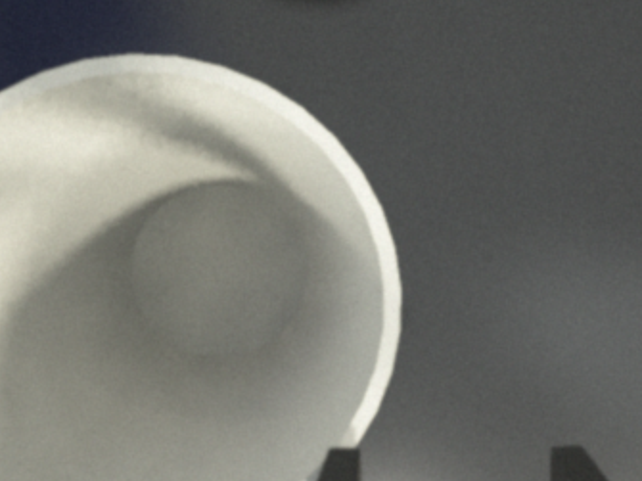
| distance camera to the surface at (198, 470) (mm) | 131 |
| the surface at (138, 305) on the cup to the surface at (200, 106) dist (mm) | 96 |
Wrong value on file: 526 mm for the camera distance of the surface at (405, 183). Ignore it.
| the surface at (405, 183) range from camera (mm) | 204 |
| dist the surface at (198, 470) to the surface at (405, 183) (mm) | 116 |
